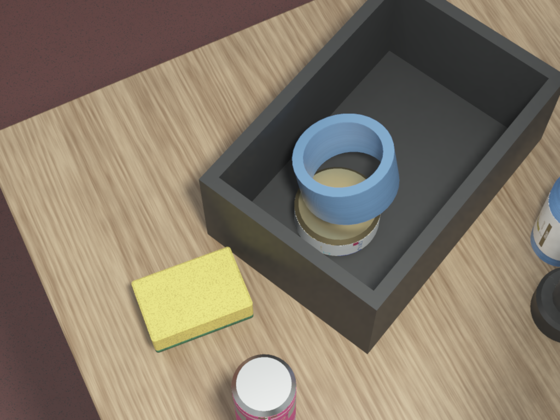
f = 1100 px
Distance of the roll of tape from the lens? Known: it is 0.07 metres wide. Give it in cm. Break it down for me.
Physical size = 7.0 cm (from the question)
Edges: (298, 183), (395, 155)
Apparent size = √((395 - 298)² + (183 - 155)²) = 101 px
Distance from the camera = focal length × physical size / apparent size = 1100 × 7.0 / 101 = 76.2 cm
